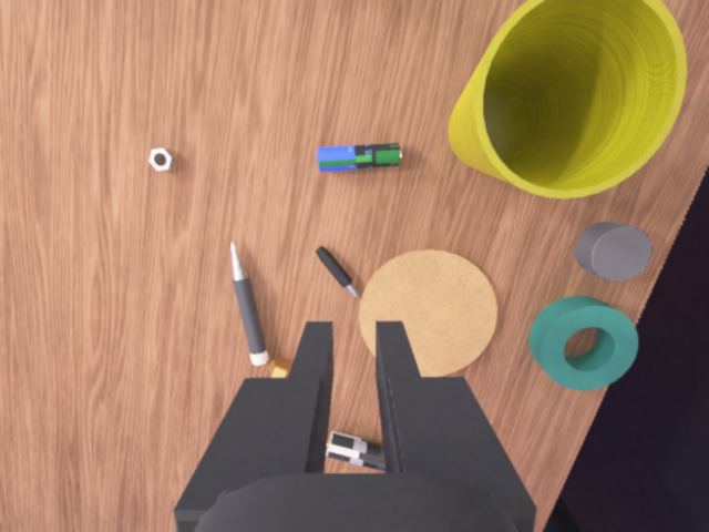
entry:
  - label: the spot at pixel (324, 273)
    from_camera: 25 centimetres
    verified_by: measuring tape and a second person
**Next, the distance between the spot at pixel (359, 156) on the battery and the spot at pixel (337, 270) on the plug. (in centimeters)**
7.4 centimetres

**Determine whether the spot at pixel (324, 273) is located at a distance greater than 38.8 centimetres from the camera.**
no

